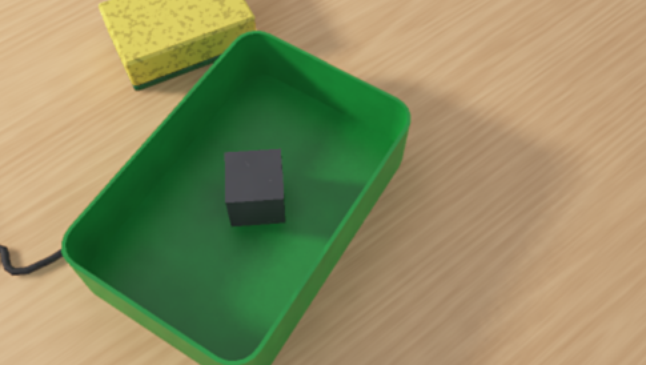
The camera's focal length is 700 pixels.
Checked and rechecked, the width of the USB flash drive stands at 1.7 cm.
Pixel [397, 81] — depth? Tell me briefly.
The range from the camera to pixel [397, 81] is 49.4 cm.
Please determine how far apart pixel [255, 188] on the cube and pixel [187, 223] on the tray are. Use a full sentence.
A straight line from pixel [255, 188] on the cube to pixel [187, 223] on the tray would be 5.6 cm long.
